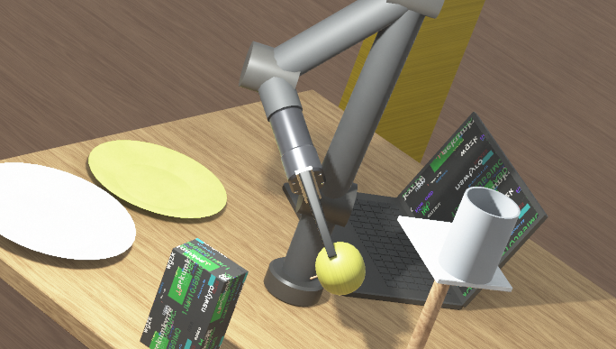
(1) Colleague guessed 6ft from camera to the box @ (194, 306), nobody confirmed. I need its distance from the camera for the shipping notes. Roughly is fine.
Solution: 12ft.
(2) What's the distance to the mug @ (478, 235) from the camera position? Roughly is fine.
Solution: 11ft.
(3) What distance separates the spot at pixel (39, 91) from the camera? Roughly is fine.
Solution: 19ft.
